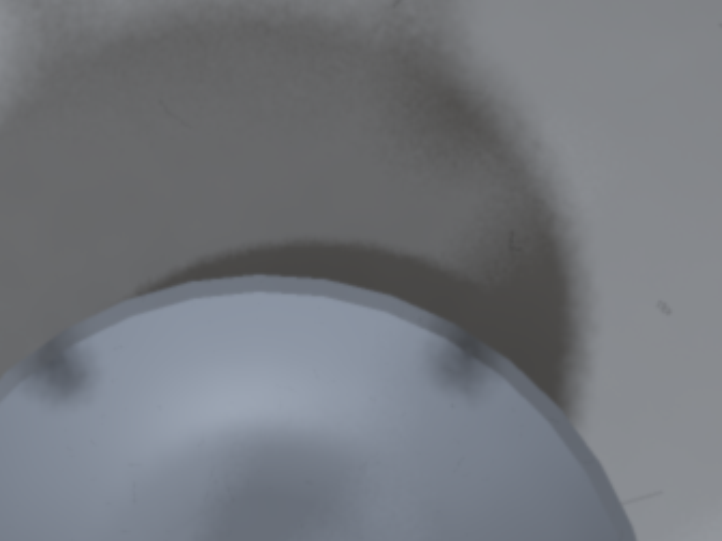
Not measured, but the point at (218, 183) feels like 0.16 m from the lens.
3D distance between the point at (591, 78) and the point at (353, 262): 0.065 m.
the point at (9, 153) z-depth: 0.189 m.
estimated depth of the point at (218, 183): 0.193 m.
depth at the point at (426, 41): 0.202 m.
